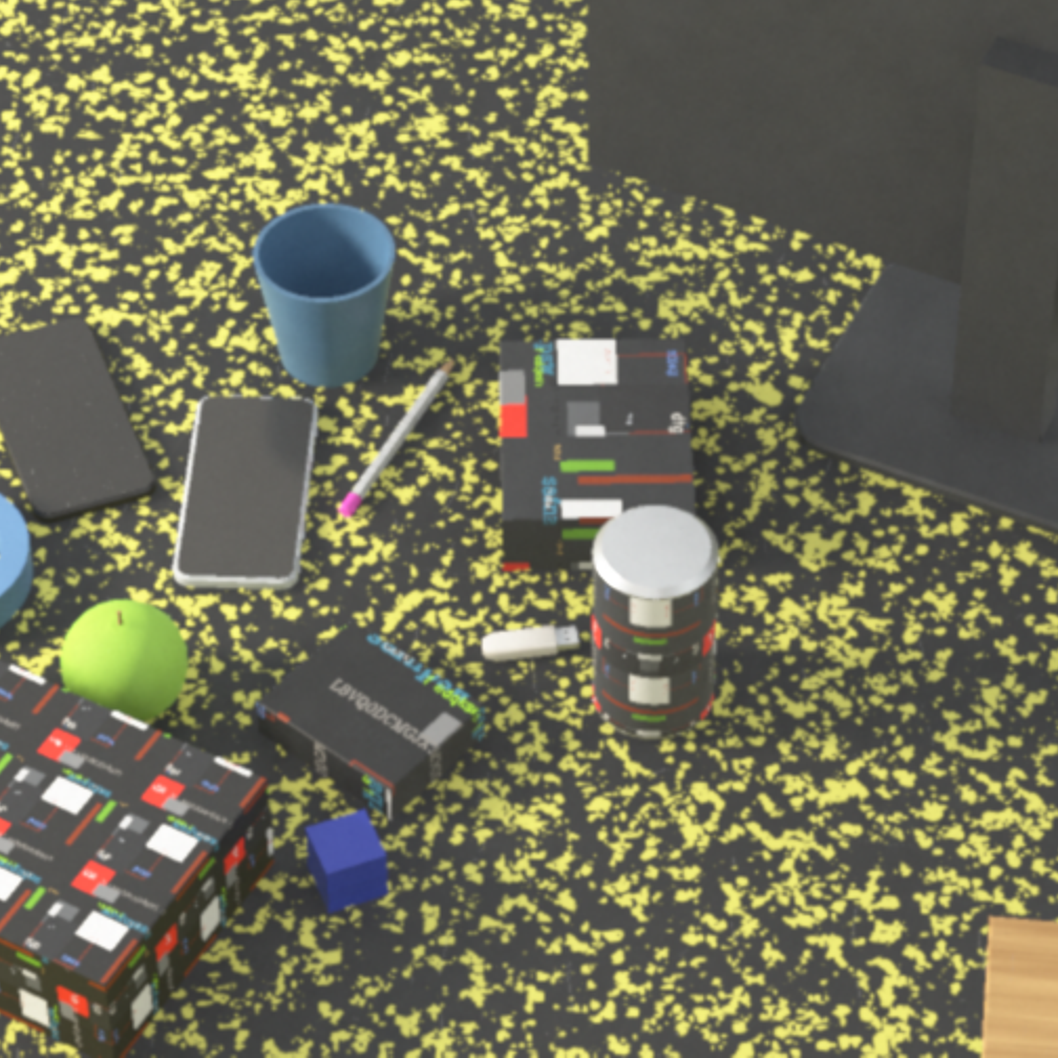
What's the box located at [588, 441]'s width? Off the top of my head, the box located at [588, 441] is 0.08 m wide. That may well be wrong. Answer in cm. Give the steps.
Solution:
Distance from the camera ≈ 249.5 cm
Edges: (502, 456), (691, 452)
Apparent size = √((691 − 502)² + (456 − 452)²) = 189 px
Focal length ≈ 4450 px
Physical size = distance from the camera × apparent size ÷ focal length = 249.5 × 189 ÷ 4450 = 10.6 cm
